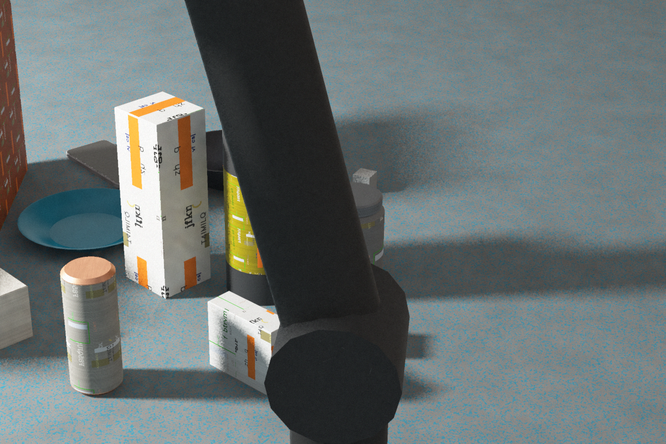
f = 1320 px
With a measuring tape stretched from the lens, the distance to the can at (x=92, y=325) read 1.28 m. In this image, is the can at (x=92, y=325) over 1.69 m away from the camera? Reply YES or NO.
NO.

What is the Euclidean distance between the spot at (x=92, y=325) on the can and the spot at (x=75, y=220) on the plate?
Approximately 0.4 m.

